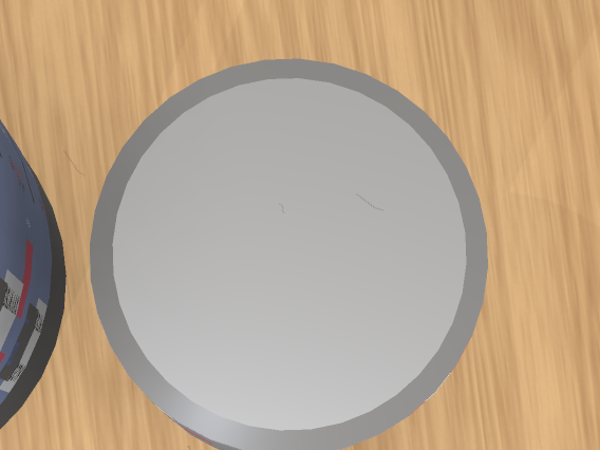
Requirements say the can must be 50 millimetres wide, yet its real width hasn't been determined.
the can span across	65 millimetres
